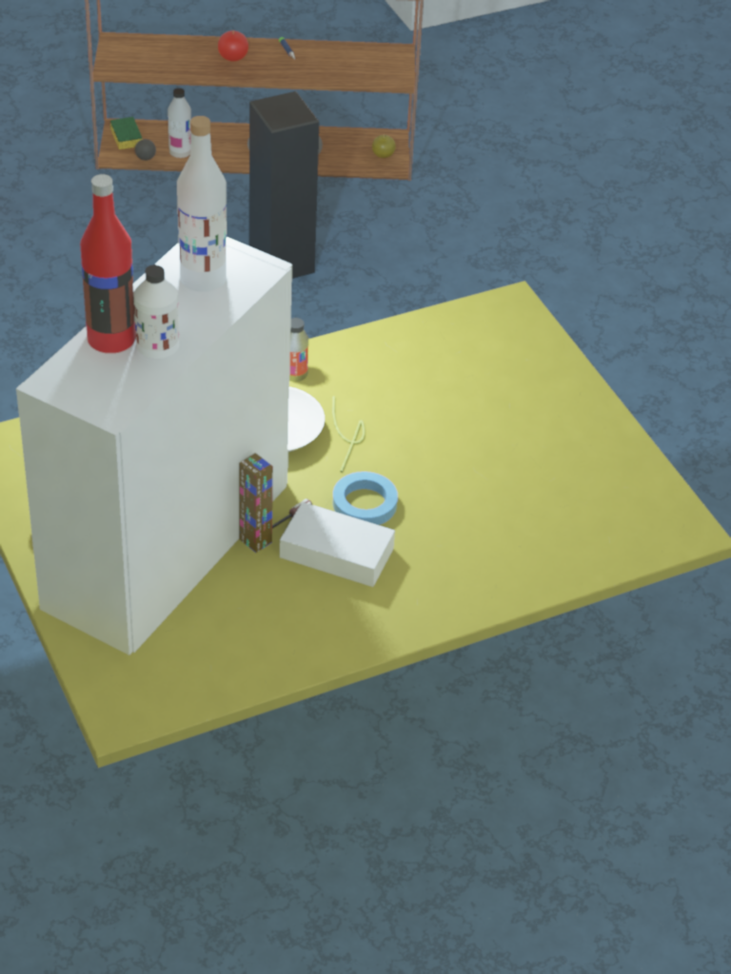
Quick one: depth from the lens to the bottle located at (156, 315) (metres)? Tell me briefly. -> Depth: 3.08 m.
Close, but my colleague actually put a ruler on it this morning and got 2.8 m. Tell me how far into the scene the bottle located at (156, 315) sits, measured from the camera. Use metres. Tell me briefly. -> 2.8 m.
